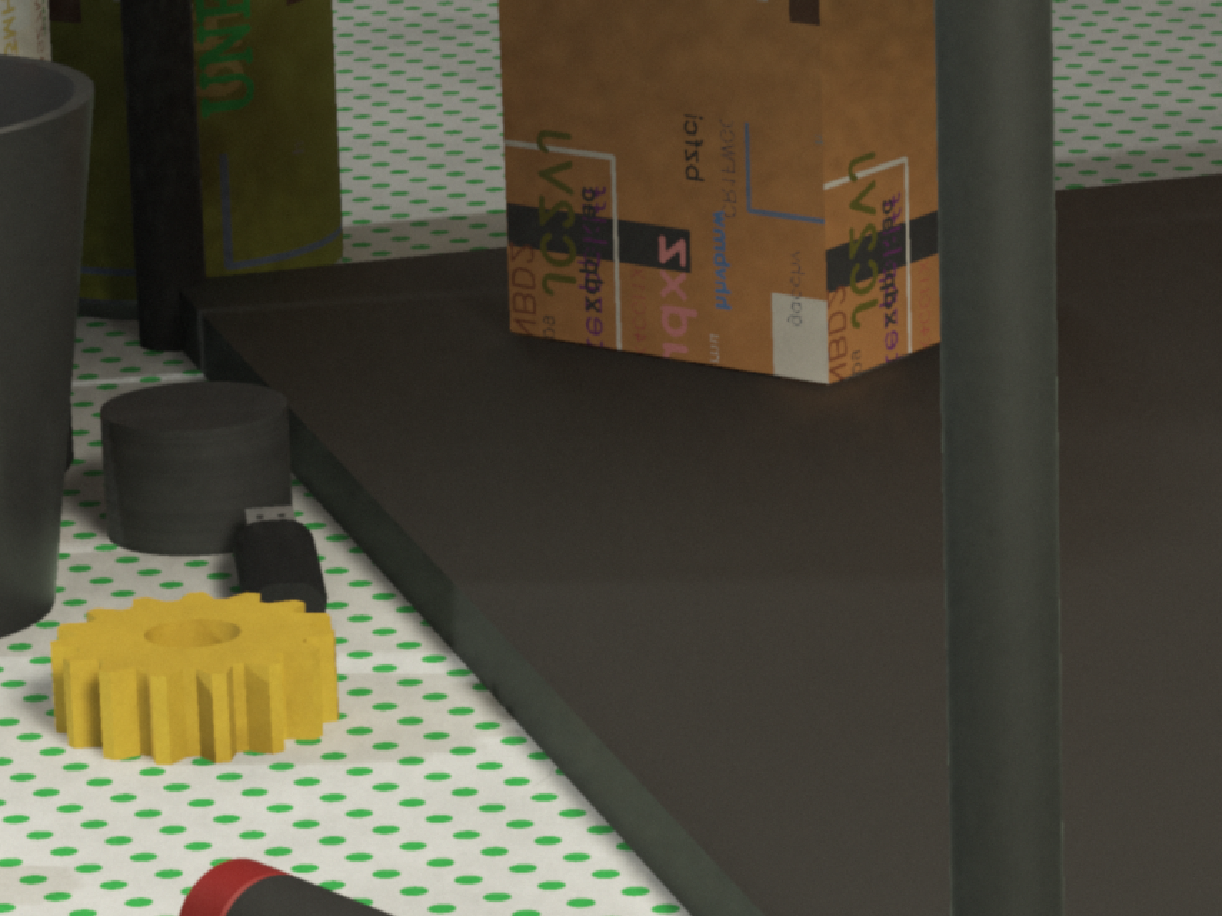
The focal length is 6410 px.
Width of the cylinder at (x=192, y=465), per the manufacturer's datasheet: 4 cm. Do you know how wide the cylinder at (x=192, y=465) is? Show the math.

Real size ≈ 4.0 cm (your figure)
No estimate is needed, so the answer is 4.0 cm.
